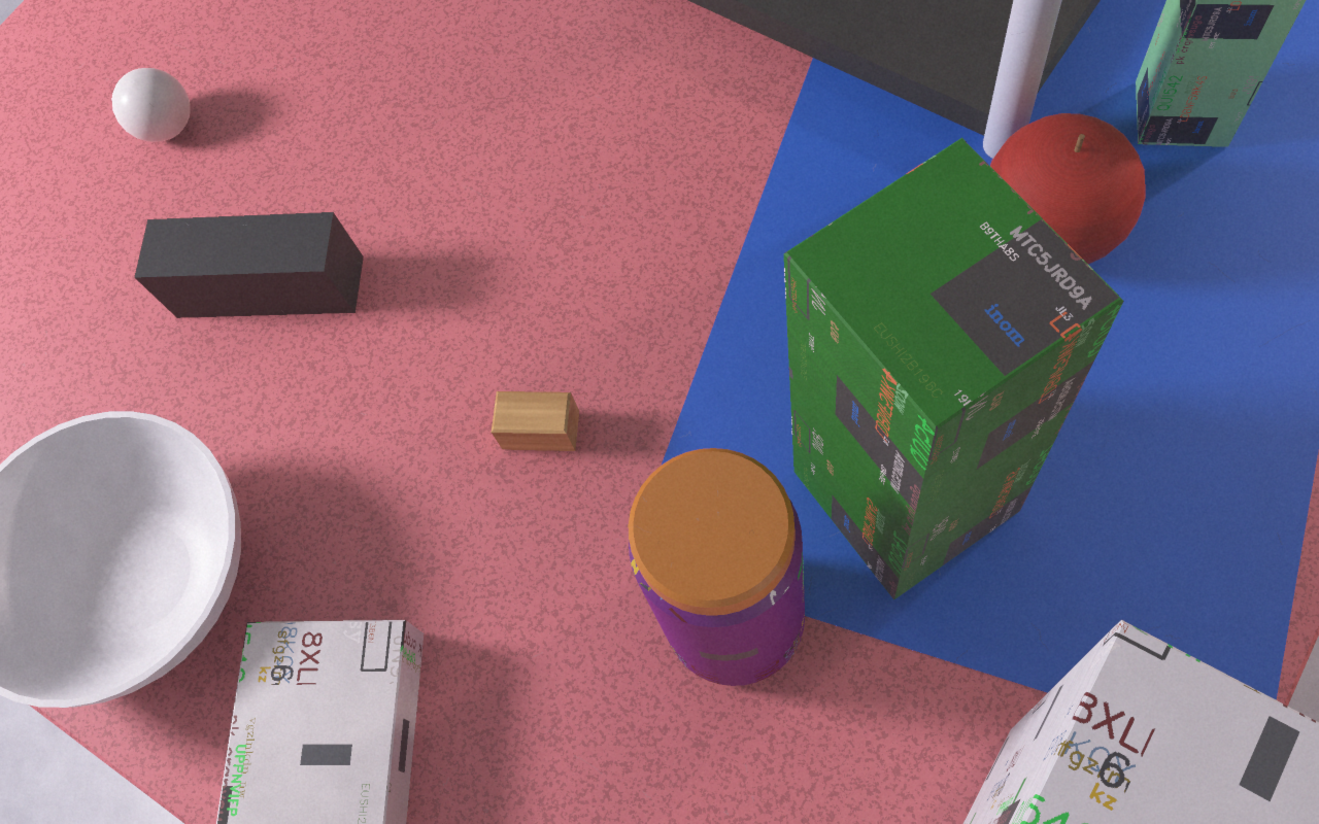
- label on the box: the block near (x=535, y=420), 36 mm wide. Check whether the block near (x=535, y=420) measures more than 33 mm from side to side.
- yes
